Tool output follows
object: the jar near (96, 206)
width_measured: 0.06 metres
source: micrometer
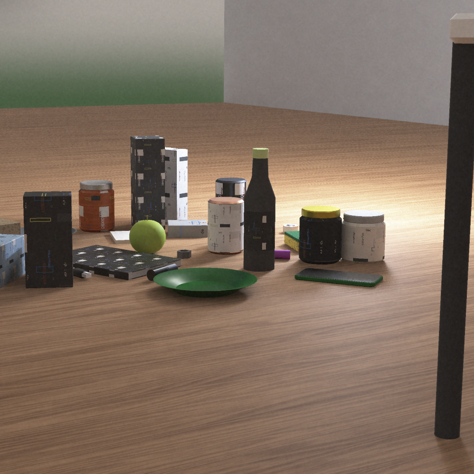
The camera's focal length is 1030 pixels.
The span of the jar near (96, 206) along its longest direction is 0.09 metres.
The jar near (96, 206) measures 0.06 metres across.
